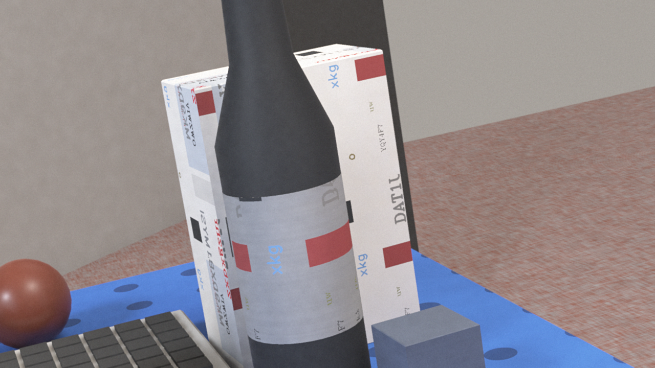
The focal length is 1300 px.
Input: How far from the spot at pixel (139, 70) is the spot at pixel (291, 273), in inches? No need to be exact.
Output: ~159 inches
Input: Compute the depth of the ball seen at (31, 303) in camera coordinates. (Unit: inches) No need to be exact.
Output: ~31 inches
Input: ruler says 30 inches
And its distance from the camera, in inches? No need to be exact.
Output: 30 inches
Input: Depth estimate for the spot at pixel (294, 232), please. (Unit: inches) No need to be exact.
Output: ~24 inches
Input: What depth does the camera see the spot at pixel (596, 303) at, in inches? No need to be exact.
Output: ~123 inches
